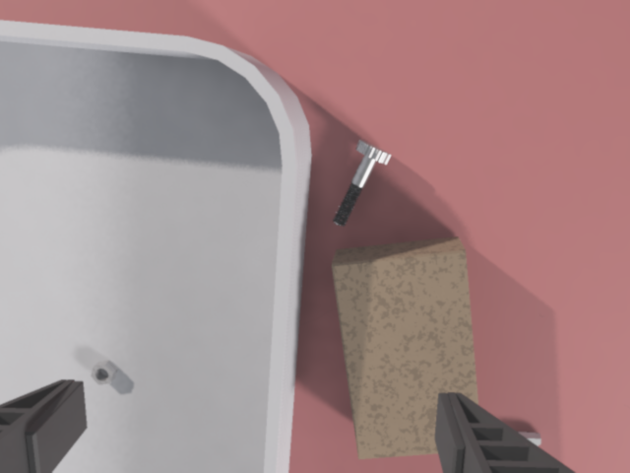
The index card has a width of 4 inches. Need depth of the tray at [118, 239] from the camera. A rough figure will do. 10 inches
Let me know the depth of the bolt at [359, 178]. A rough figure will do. 9 inches
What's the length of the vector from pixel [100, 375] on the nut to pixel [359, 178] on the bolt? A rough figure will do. 6 inches
